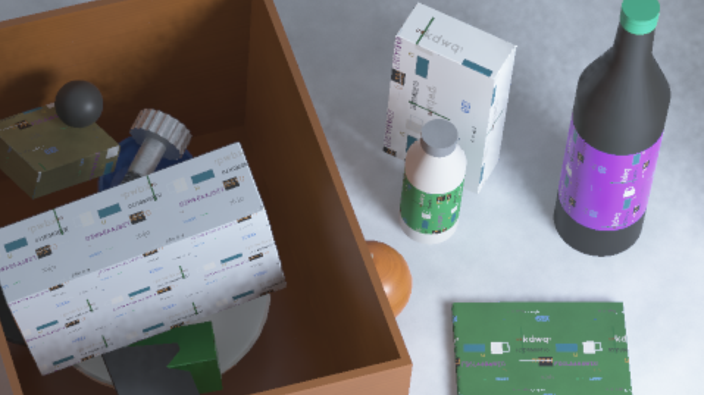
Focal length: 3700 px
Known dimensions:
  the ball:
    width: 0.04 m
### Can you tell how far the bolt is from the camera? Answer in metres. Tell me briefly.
The camera depth at the bolt is 3.17 m.

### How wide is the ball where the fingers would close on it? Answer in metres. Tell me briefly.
In reality, the ball is 0.04 m wide.

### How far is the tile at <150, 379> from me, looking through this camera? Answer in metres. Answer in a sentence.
The distance between the lens and the tile at <150, 379> is 3.08 m.

